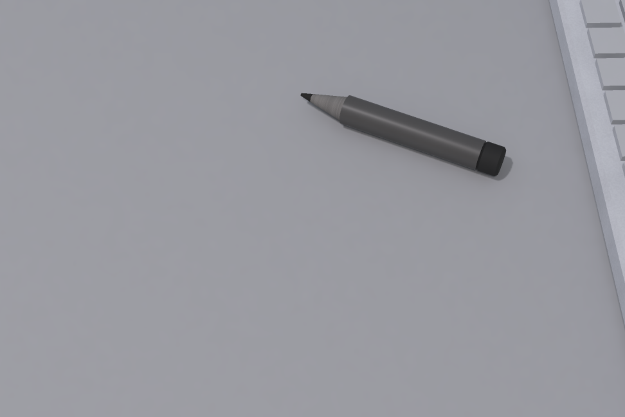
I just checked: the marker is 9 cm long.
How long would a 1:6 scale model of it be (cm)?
It works out to 1.5 cm.
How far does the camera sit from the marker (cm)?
The camera is 33.1 cm from the marker.
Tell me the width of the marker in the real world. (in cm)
1.2 cm
